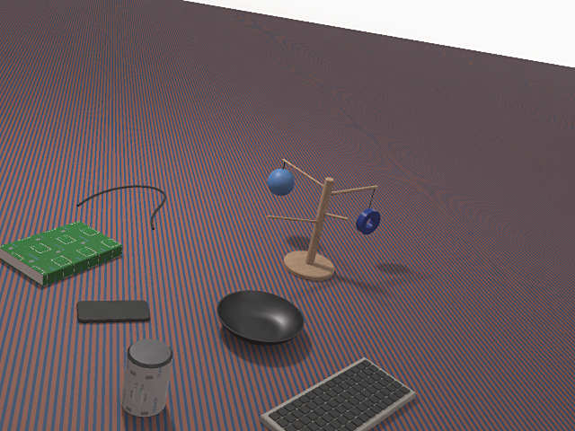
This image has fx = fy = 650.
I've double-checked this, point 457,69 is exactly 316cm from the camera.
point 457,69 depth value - 316cm.
